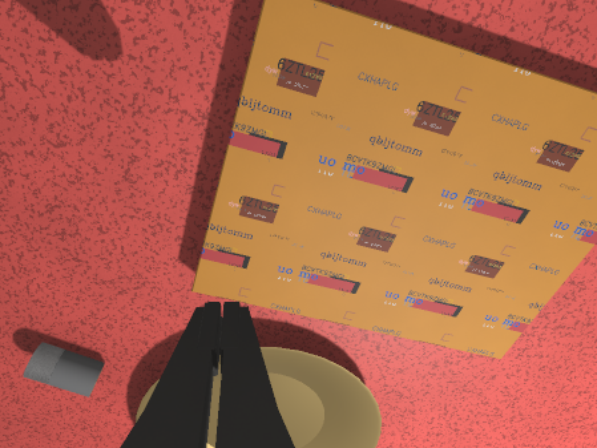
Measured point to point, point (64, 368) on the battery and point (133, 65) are 220 millimetres apart.
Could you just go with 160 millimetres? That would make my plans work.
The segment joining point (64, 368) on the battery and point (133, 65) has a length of 220 millimetres.
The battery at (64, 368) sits 240 millimetres from the camera.
